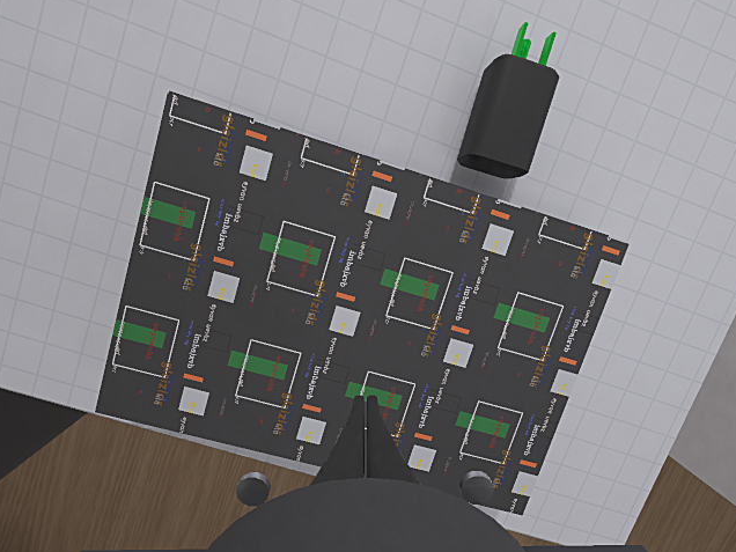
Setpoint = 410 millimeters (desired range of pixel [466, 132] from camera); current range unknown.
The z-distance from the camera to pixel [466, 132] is 187 millimeters.
